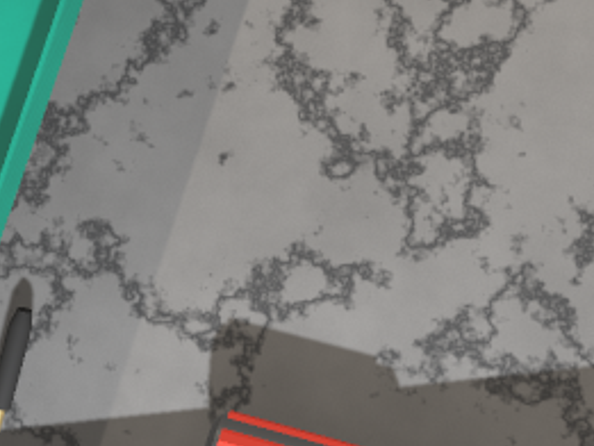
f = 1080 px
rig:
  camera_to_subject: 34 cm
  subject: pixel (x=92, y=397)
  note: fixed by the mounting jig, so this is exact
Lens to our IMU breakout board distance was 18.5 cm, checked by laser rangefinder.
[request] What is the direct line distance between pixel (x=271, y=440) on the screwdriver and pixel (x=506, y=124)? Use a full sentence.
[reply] Measured point to point, pixel (x=271, y=440) on the screwdriver and pixel (x=506, y=124) are 11.3 cm apart.
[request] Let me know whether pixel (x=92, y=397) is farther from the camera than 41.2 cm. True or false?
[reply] False
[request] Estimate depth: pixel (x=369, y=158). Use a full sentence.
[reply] The distance from the camera to pixel (x=369, y=158) is 31.8 cm.
